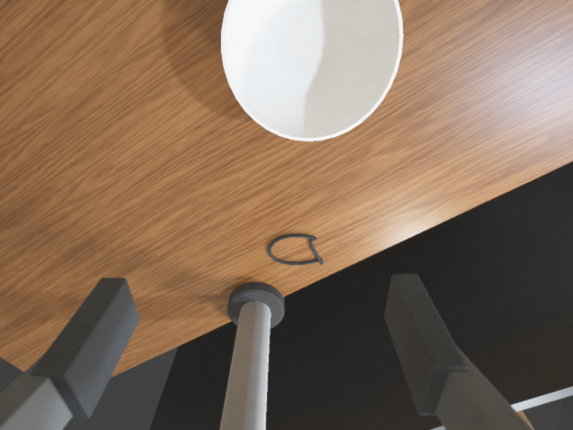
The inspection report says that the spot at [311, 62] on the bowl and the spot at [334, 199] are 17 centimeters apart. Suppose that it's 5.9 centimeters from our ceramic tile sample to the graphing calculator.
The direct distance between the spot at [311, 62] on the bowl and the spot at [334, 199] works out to 17 centimeters.
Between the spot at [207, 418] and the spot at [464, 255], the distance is 65.4 centimeters.
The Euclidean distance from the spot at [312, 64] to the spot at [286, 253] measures 25.2 centimeters.
